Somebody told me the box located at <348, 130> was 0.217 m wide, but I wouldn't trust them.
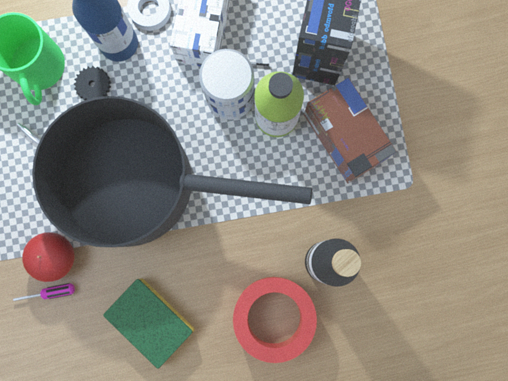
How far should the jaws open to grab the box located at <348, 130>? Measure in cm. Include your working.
Distance from the camera: about 87.3 cm
Edges: (323, 146), (372, 114)
Size in the image = sqrt((372 - 323)^2 + (146 - 114)^2) = 59 px
Focal length: about 620 px
Real size = distance from the camera * size in the image / focal length = 87.3 * 59 / 620 = 8.3 cm
